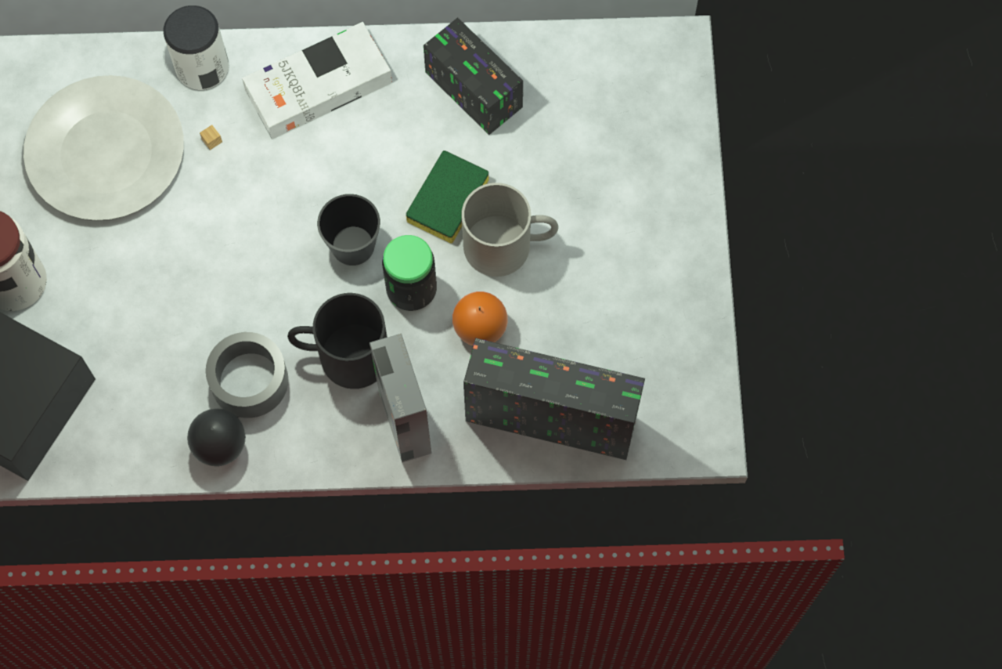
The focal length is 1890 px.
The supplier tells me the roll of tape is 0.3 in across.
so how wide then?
Roughly 0.3 ft. The 0.3 in figure must have the wrong number or unit.
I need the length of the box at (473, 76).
0.5 ft
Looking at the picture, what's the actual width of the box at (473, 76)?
0.3 ft
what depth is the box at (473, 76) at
8.3 ft
